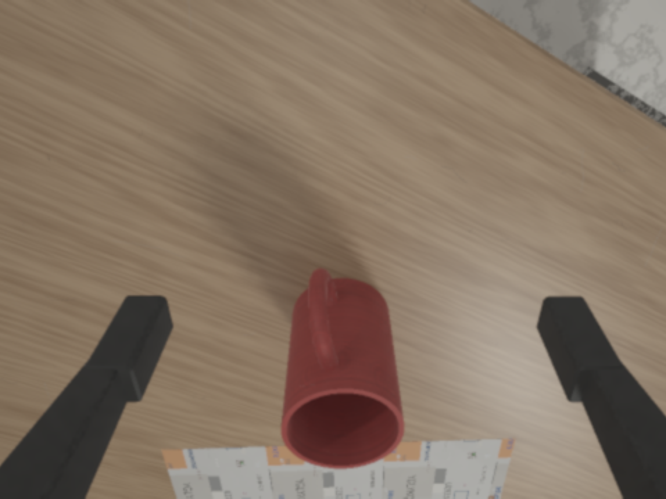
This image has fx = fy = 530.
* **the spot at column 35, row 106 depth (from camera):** 286 millimeters
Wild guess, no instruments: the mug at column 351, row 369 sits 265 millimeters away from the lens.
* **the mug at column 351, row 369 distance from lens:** 279 millimeters
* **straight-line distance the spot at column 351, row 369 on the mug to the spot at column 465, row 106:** 155 millimeters
